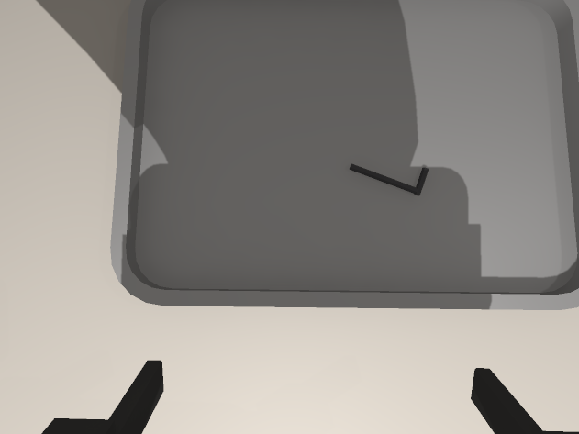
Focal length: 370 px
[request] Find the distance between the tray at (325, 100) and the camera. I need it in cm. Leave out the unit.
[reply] 18.3
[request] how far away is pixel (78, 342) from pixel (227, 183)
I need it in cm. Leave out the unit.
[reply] 10
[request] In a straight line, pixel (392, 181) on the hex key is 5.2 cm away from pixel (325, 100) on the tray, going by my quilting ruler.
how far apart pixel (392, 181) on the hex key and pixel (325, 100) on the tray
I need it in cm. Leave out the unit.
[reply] 5.2
